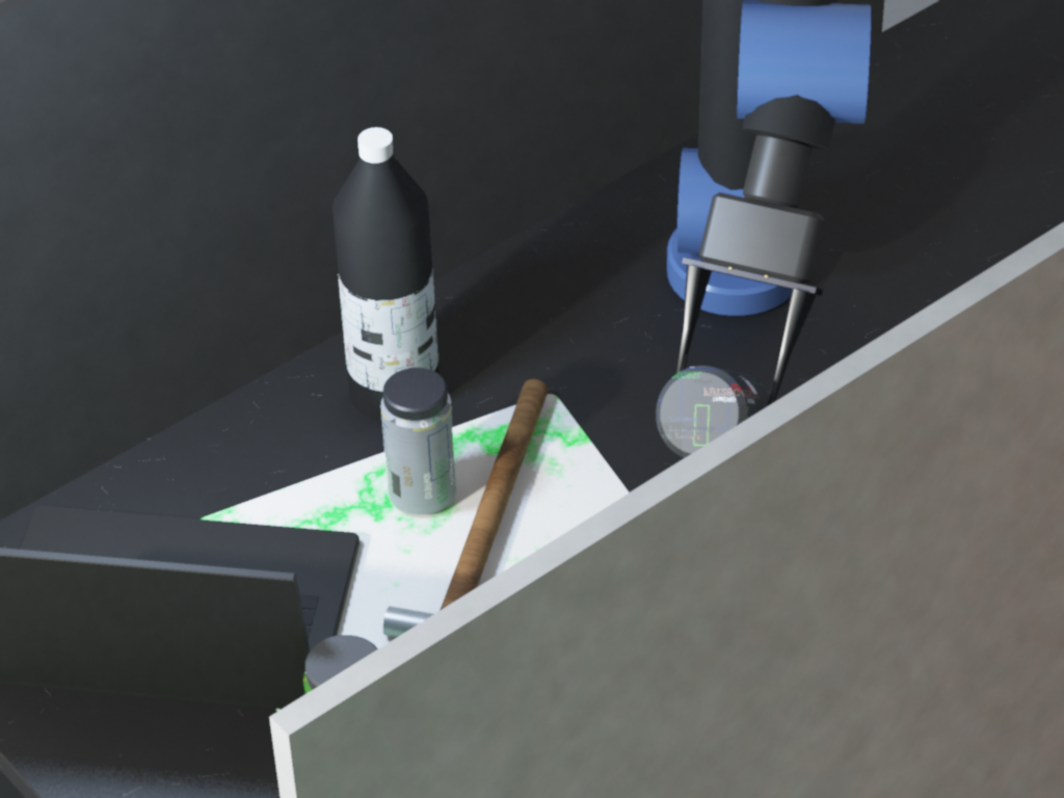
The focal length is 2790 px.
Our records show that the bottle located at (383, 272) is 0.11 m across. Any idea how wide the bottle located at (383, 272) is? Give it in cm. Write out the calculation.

Actual size = 11.0 cm, as given
Answer: 11.0 cm
